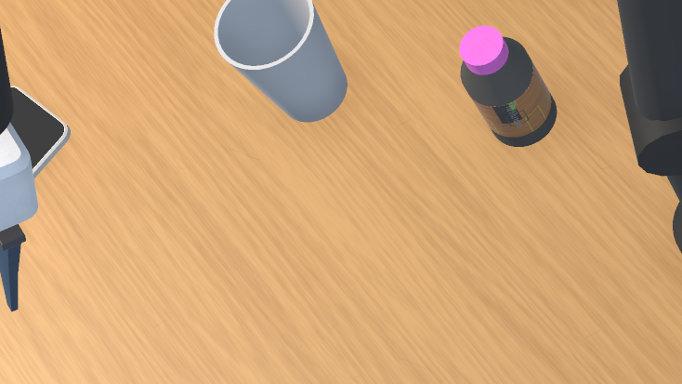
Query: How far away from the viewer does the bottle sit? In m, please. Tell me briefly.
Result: Measured from the camera, the bottle is 1.67 m away.
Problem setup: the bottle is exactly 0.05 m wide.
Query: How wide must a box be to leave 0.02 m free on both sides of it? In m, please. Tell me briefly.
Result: That would be 0.09 m.
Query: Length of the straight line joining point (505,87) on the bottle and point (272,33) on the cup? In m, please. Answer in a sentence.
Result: The direct distance between point (505,87) on the bottle and point (272,33) on the cup works out to 0.21 m.
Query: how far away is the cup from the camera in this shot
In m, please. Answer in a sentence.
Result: The cup has a depth from the camera of 1.9 m.
